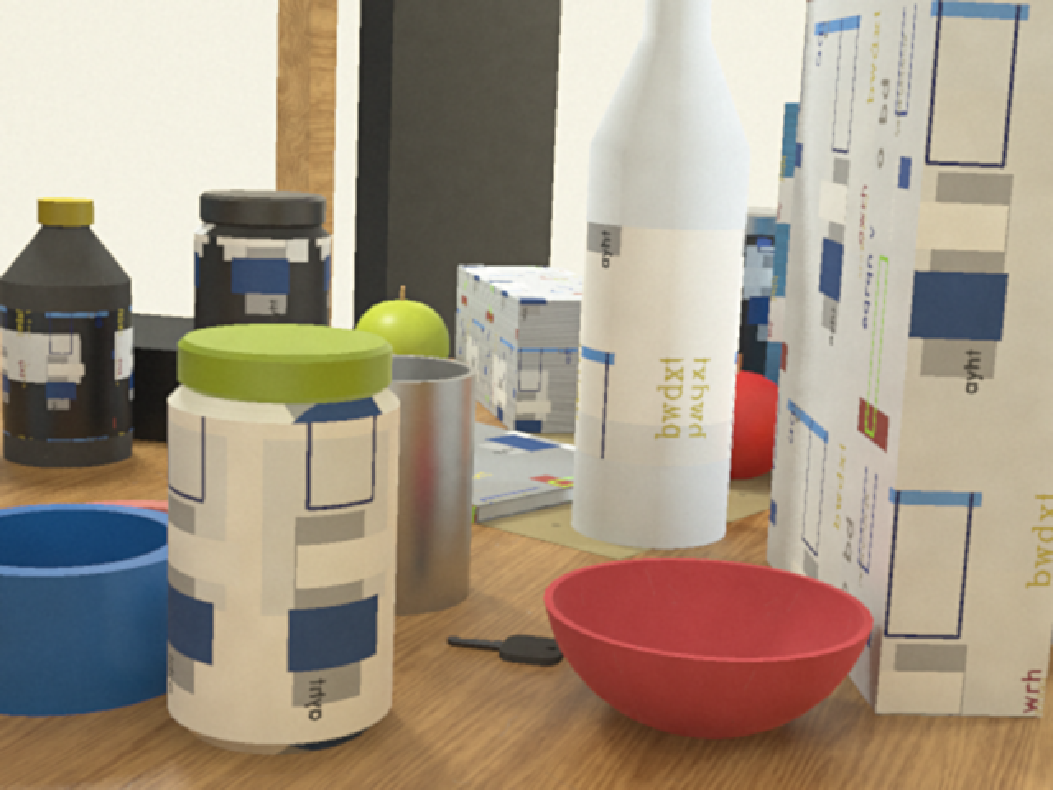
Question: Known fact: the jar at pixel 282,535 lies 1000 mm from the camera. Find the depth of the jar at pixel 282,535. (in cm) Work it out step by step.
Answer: Depth ≈ 100.0 cm (your figure)
So the depth is 100.0 cm.
